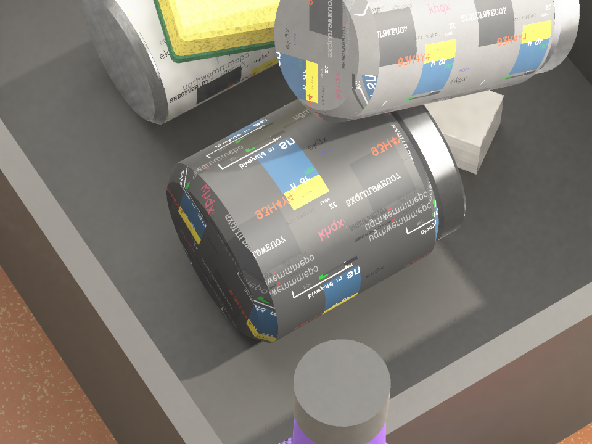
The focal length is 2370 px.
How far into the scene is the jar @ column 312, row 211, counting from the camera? 1010 millimeters.
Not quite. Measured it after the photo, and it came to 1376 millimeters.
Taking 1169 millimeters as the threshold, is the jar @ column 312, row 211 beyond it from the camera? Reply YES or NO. YES.
